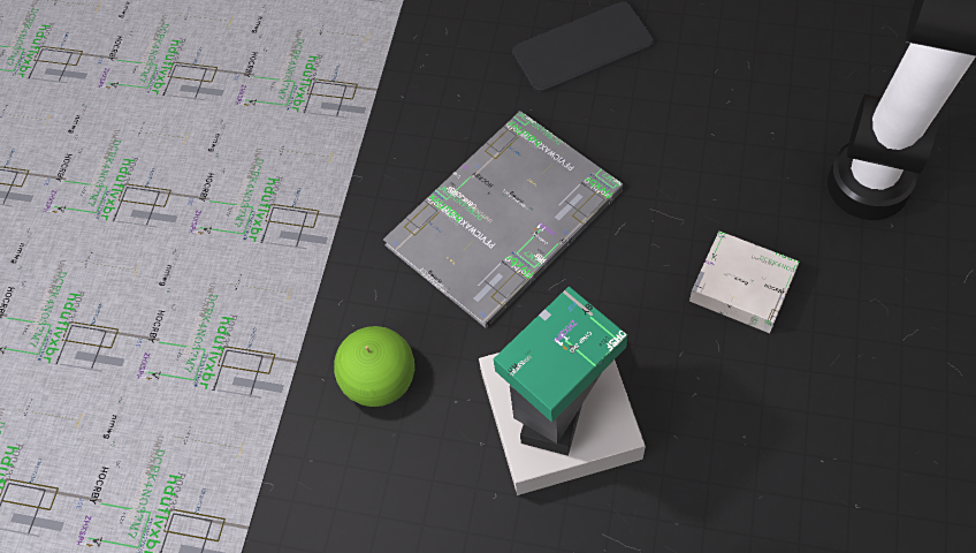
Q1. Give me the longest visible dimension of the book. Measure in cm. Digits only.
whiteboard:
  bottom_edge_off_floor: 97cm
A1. 21.2

